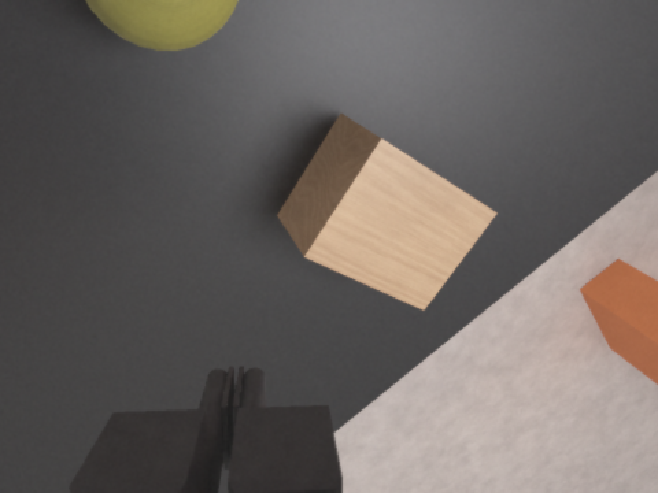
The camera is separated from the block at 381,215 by 173 mm.
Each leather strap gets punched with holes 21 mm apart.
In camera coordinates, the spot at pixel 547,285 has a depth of 1598 mm.
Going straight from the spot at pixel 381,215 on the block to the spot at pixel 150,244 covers 84 mm.
